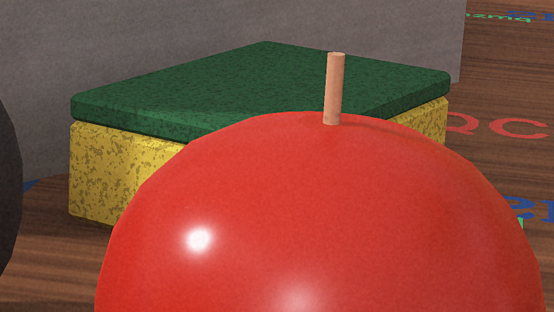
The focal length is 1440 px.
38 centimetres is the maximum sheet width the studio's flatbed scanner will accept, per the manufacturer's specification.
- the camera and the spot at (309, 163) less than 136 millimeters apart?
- nope
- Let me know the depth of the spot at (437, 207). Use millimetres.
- roughly 194 millimeters
